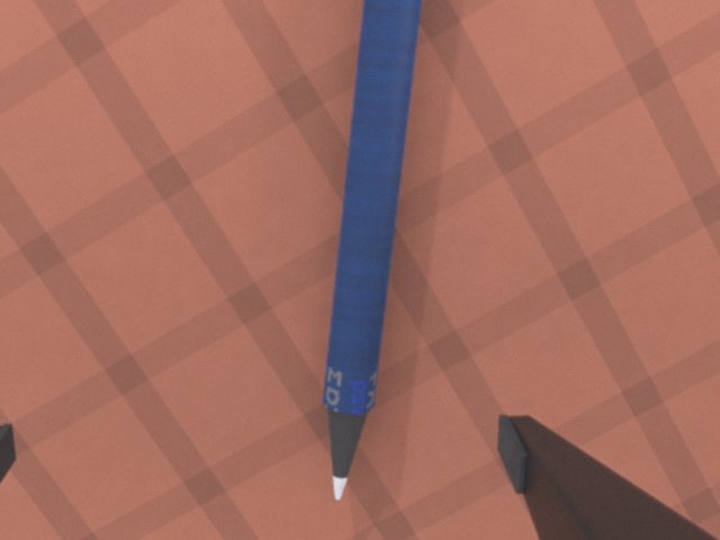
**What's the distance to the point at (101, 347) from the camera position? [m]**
0.158 m

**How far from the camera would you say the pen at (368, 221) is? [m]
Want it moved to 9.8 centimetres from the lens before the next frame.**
0.146 m

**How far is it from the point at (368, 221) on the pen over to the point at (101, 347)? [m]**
0.053 m

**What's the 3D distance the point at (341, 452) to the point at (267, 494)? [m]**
0.019 m

